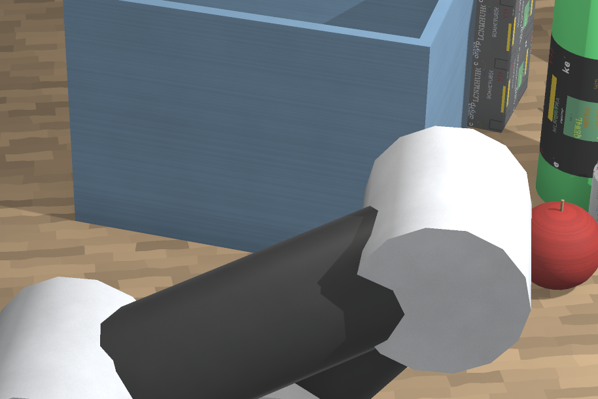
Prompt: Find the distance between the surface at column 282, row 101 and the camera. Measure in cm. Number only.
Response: 149

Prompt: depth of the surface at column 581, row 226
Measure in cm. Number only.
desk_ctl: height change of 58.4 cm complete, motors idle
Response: 150.7

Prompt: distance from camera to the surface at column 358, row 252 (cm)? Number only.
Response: 113.1

